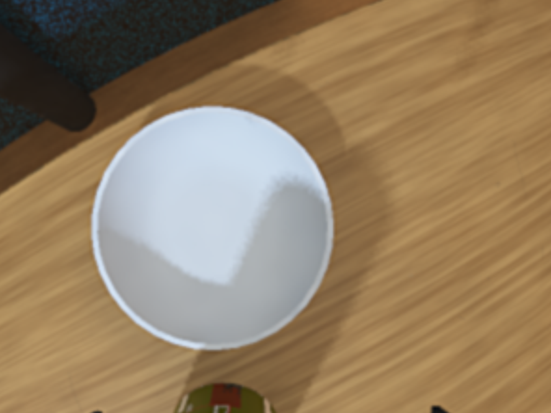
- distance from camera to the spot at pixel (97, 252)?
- Roughly 0.21m.
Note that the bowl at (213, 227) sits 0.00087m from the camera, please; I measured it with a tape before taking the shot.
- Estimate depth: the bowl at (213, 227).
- About 0.24m, going by the photo. Is 0.00087m a typo?
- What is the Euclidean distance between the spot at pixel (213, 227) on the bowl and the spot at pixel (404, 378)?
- About 0.15m, straight-line.
